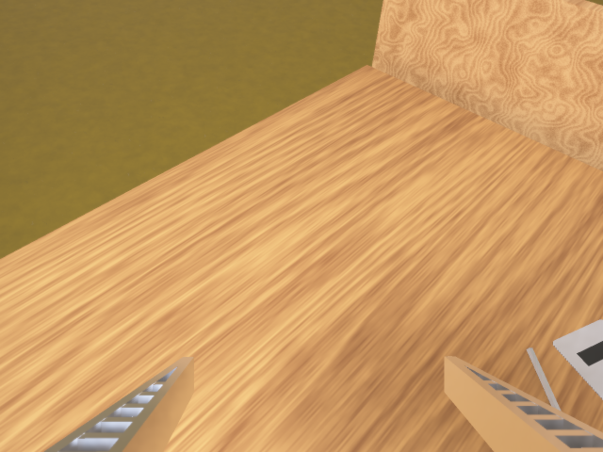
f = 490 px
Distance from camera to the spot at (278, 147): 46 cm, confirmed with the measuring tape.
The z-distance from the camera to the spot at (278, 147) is 46 cm.
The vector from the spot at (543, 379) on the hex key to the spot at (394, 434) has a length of 10 cm.
